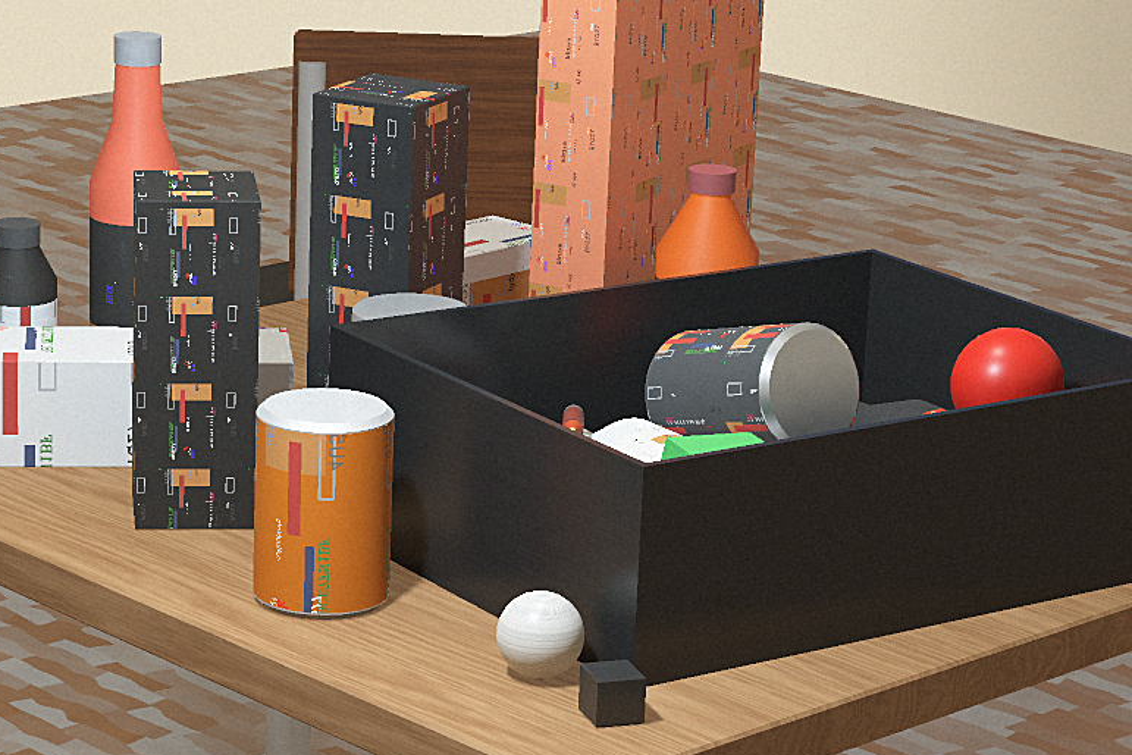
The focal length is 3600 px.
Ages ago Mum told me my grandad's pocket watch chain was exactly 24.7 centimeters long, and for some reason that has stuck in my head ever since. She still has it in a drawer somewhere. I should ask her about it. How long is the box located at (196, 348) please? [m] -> 0.21
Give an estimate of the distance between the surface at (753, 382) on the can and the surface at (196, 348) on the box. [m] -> 0.31
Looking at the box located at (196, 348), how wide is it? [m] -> 0.07
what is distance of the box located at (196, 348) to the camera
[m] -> 2.04
